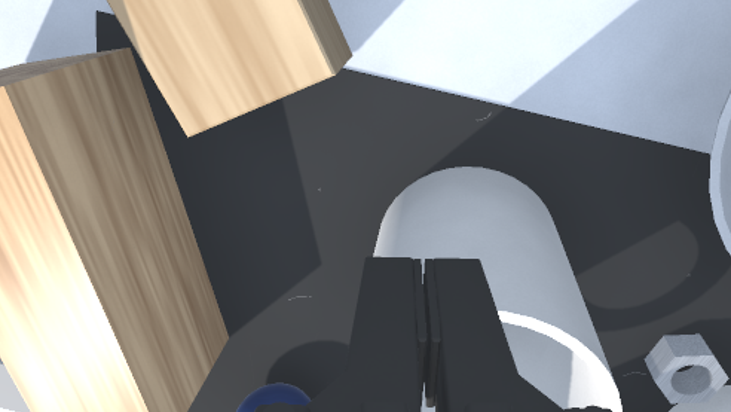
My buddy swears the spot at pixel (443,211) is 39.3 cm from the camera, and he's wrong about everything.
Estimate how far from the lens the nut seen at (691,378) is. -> 22.9 cm, roughly.
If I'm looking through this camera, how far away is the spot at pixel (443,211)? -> Around 17.6 cm.
